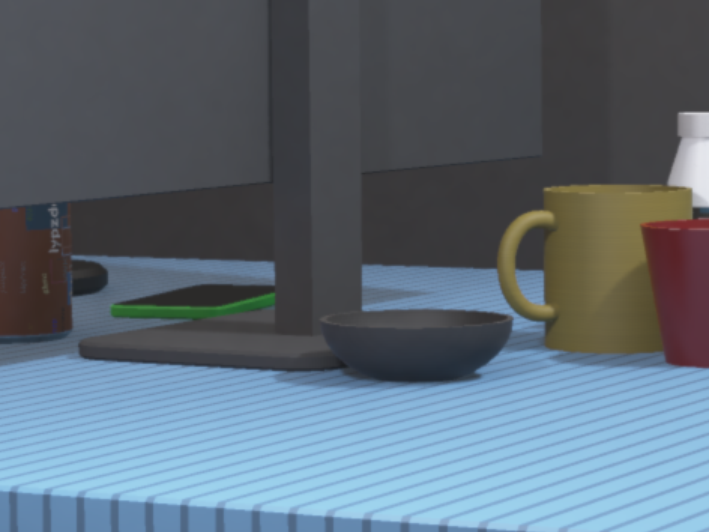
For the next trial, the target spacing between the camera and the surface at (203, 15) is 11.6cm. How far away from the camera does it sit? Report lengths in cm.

About 170.5cm.

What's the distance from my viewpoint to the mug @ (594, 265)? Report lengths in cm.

About 174.7cm.

